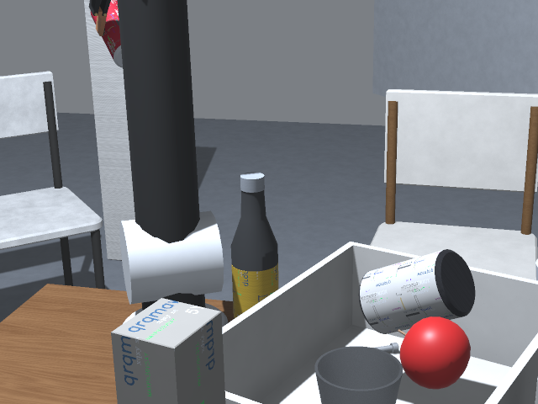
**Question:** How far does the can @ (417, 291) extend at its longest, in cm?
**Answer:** Approximately 12.6 cm

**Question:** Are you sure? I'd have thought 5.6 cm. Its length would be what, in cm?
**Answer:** Approximately 12.6 cm

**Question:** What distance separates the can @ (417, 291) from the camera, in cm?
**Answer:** Approximately 90.4 cm

